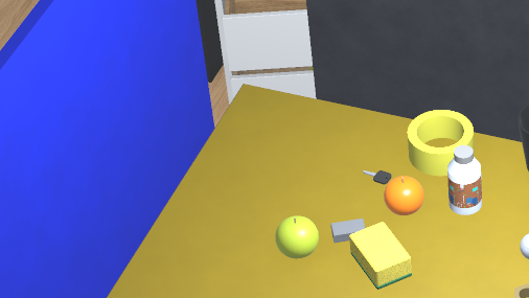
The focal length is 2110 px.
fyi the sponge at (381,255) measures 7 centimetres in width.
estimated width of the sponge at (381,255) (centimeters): 7
